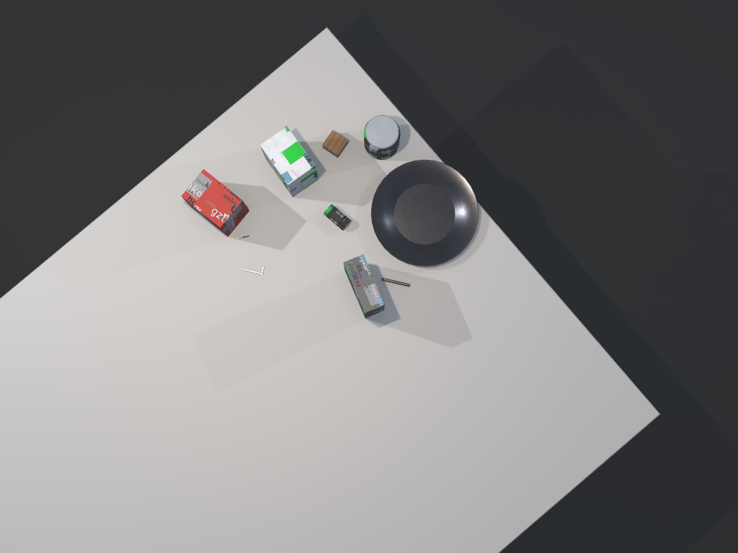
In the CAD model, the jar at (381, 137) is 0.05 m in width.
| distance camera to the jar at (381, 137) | 2.16 m |
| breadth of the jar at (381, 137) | 0.05 m |
